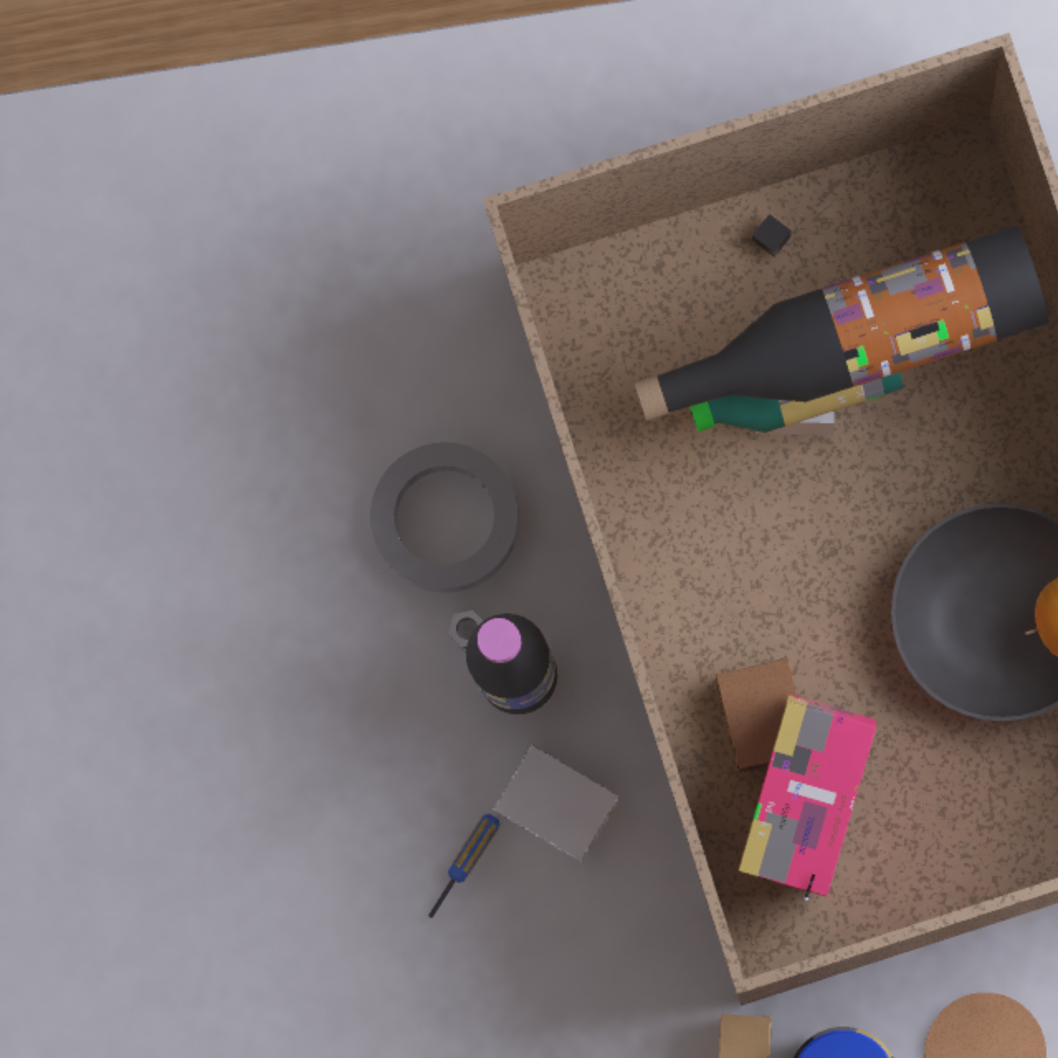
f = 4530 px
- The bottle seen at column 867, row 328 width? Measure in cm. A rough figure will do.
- Roughly 7 cm
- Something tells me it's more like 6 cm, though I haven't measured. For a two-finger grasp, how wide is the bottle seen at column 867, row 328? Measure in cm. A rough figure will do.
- Roughly 7 cm
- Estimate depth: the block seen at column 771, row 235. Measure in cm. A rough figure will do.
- Roughly 346 cm
